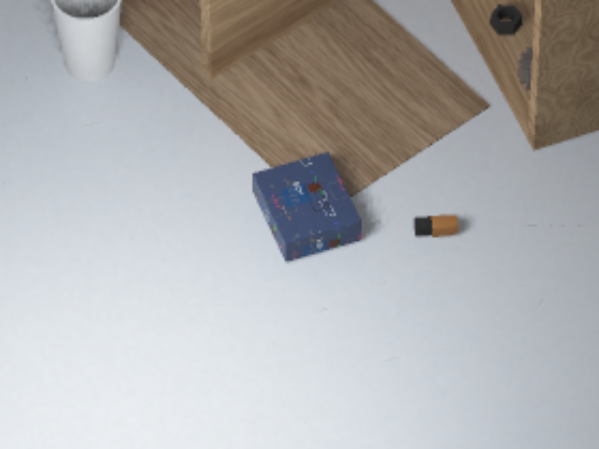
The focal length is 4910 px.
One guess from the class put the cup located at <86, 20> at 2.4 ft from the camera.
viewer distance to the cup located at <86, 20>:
14.7 ft
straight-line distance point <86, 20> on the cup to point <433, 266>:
1.3 ft
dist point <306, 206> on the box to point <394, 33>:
0.8 ft
